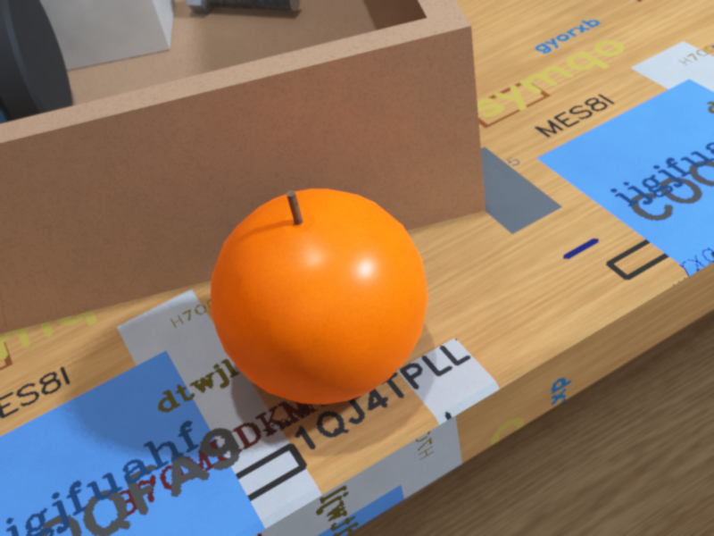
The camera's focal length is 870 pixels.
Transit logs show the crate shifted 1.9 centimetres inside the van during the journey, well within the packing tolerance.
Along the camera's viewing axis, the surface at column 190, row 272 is 31 centimetres out.
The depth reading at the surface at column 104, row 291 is 30.8 centimetres.
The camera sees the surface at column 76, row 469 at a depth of 26.4 centimetres.
